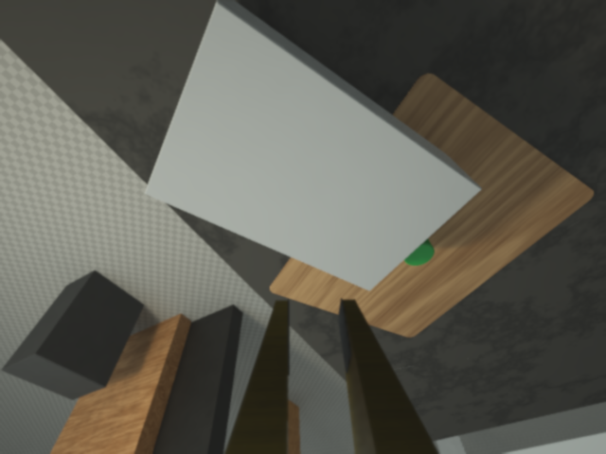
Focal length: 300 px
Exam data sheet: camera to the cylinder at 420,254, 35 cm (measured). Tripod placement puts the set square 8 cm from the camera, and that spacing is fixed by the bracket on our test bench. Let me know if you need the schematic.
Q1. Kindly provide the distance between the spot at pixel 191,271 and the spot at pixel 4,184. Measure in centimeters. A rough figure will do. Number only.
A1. 92

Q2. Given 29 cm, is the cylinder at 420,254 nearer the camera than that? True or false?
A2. false

